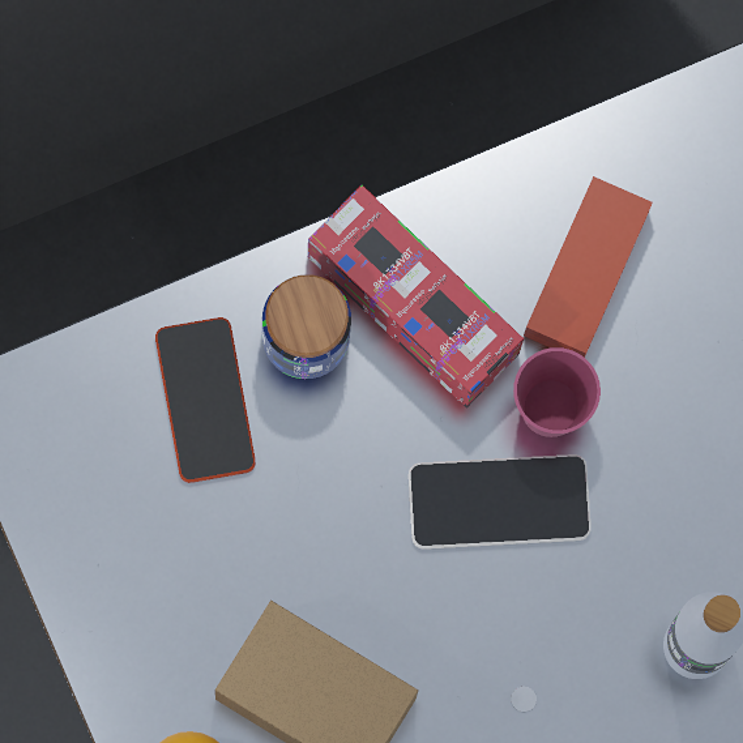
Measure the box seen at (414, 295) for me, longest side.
around 0.2 m
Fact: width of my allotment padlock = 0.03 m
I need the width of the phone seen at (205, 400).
around 0.07 m
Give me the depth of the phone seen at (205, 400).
around 4.03 m
